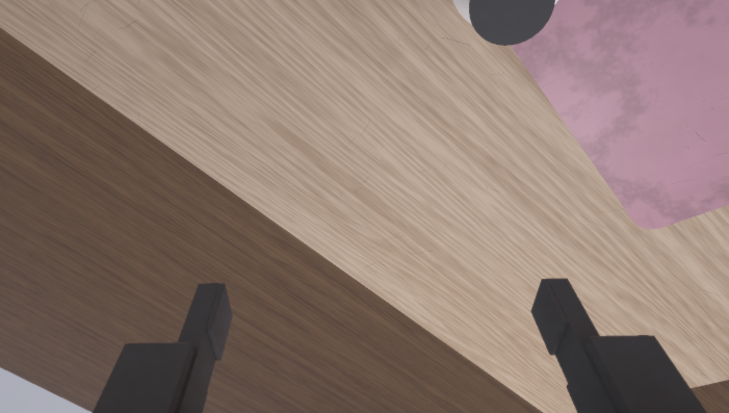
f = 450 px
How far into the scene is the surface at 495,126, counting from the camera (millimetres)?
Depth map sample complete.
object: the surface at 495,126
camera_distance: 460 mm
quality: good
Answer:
460 mm.
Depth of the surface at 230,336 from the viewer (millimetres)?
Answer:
3033 mm.
